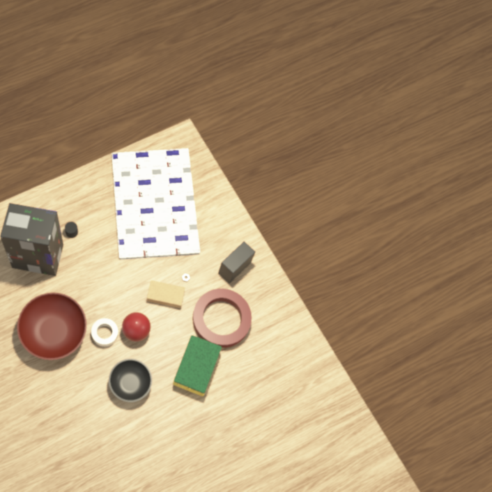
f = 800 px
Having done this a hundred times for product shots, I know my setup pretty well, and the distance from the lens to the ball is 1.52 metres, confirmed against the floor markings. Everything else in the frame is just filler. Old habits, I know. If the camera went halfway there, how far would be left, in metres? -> 0.76
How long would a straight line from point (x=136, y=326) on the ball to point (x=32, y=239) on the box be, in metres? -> 0.26
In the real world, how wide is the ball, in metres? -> 0.05
